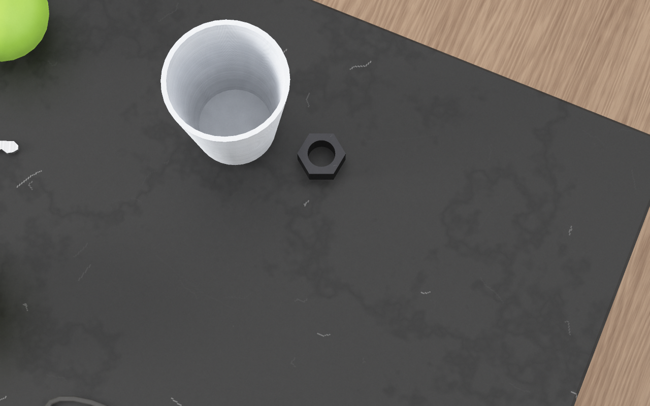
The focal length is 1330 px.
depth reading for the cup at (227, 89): 33 inches
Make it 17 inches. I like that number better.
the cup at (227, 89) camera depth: 33 inches
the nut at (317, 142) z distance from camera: 32 inches
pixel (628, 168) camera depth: 32 inches
